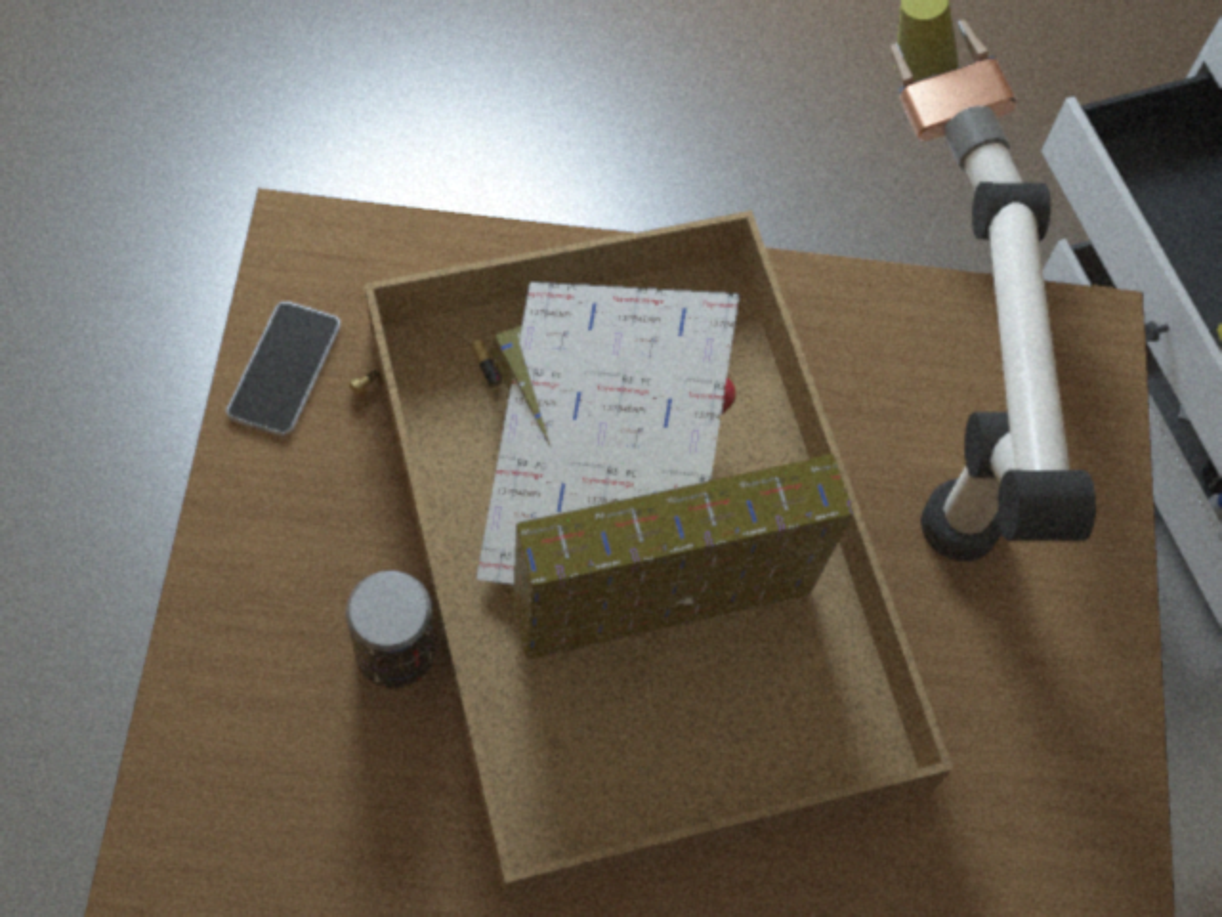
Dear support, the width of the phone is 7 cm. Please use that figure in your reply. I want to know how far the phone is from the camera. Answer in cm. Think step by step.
True size: about 7.0 cm (from the question)
Opposite edges: (254, 355), (314, 383)
Size in pixels = sqrt((314 - 254)^2 + (383 - 355)^2) = 66 px
Focal length: about 1660 px
Depth = focal length * true size / size in pixels = 1660 * 7.0 / 66 = 176.1 cm
